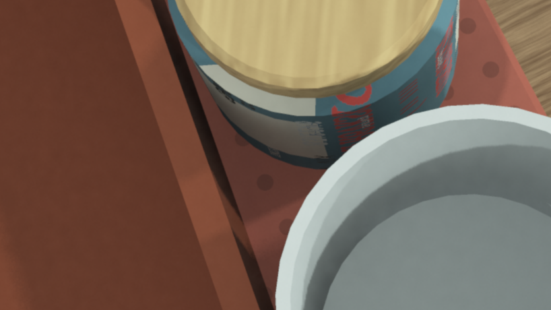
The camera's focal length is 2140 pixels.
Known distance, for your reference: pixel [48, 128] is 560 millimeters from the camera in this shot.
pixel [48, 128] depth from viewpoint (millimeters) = 560
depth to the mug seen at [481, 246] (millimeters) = 545
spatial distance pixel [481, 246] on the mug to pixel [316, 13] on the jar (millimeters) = 111
